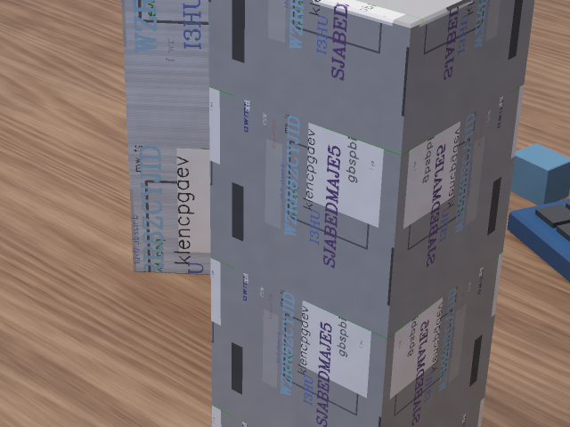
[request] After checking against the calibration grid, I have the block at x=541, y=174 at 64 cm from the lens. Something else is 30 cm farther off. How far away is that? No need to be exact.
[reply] 94 cm
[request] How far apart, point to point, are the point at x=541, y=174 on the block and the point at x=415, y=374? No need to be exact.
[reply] 27 cm
